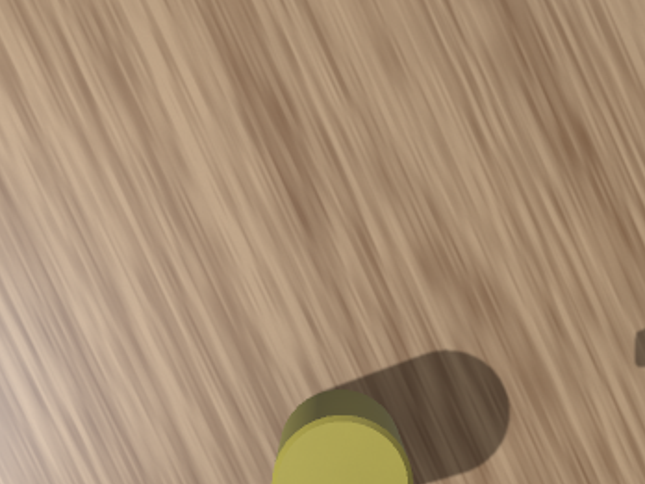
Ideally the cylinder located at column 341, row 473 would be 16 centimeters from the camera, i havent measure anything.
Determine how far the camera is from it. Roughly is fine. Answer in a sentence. The cylinder located at column 341, row 473 sits 24 centimeters from the camera.
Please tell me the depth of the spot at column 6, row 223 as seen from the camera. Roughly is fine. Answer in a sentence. Along the camera's viewing axis, the spot at column 6, row 223 is 29 centimeters out.
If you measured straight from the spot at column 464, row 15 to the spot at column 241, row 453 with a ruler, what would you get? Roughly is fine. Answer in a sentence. The Euclidean distance from the spot at column 464, row 15 to the spot at column 241, row 453 measures 15 centimeters.
